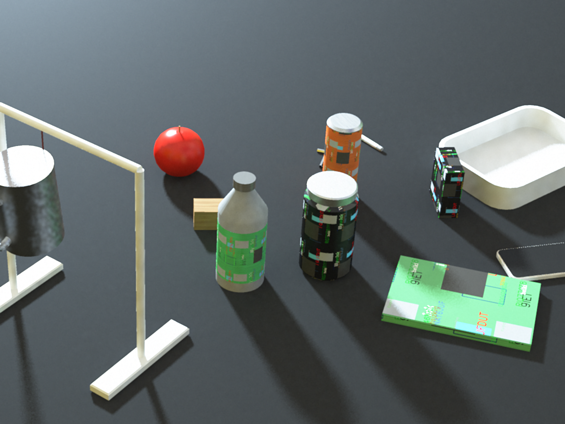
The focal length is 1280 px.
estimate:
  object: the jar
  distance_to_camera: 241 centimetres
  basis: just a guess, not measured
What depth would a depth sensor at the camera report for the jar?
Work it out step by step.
Real size ≈ 7.4 cm
Edges: (301, 223), (355, 228)
Size in the image = √((355 − 301)² + (228 − 223)²) = 54 px
Depth = focal length × real size / size in the image = 1280 × 7.4 / 54 = 175.4 cm
